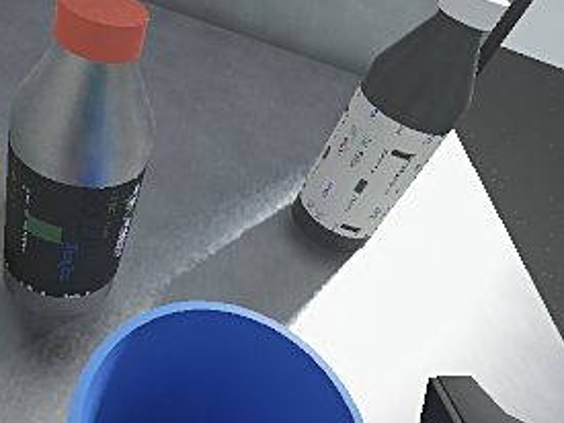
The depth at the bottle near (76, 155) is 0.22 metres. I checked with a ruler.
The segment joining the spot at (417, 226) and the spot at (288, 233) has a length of 0.158 metres.
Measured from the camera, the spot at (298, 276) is 0.414 metres away.
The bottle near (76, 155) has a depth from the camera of 0.22 metres.
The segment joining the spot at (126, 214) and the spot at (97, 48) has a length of 0.096 metres.
